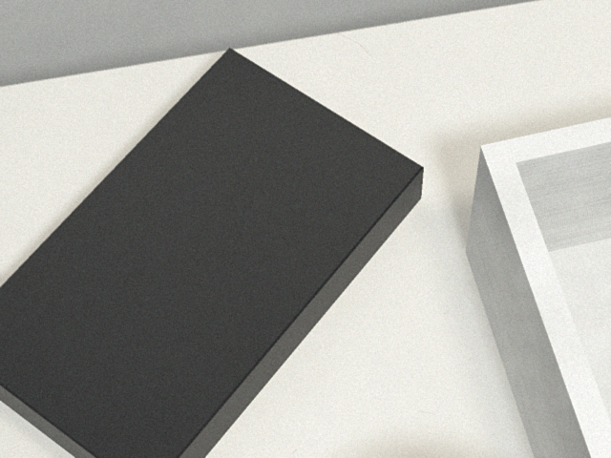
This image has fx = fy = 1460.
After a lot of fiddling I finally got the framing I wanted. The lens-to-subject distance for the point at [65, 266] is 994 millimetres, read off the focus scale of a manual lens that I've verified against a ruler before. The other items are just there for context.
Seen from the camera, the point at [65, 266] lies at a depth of 994 millimetres.
